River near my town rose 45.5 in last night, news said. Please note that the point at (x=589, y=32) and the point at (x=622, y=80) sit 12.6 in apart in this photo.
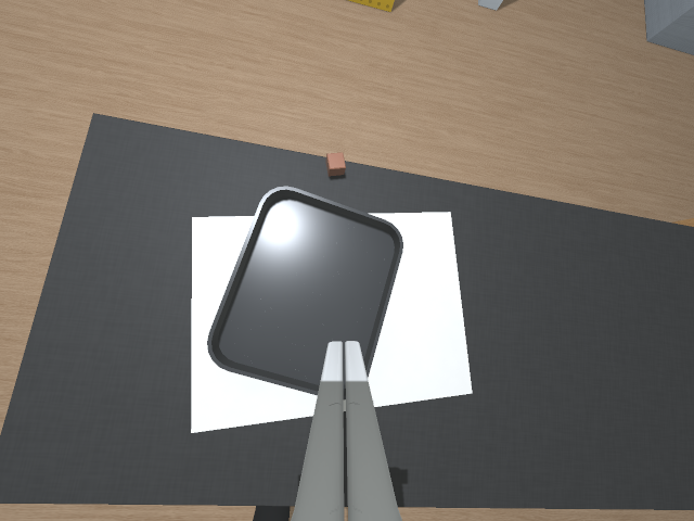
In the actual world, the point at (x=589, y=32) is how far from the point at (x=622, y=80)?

12.6 in

